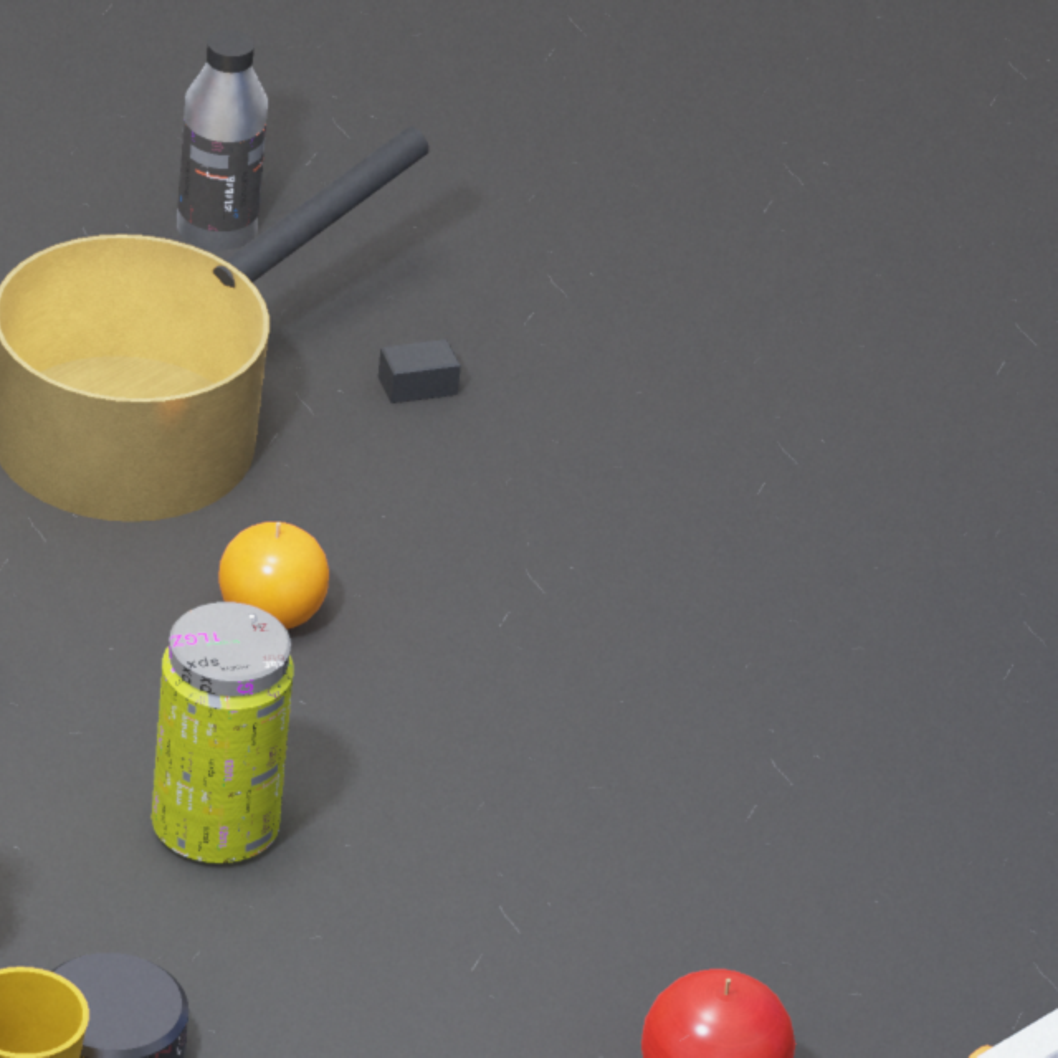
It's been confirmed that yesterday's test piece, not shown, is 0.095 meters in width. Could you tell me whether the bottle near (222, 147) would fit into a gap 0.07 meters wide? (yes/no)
Yes.

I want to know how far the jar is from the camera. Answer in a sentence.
Its depth is about 3.25 meters.

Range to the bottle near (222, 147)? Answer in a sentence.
I'd estimate 3.73 meters.

